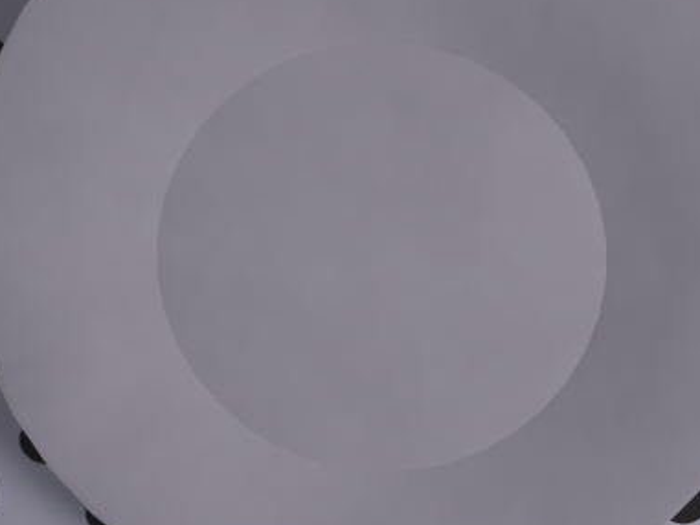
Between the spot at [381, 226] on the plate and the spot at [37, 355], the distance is 11.5 centimetres.
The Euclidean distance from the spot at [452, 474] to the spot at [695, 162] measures 12.8 centimetres.
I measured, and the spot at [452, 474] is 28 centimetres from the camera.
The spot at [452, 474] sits 28 centimetres from the camera.
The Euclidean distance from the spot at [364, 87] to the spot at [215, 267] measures 7.3 centimetres.
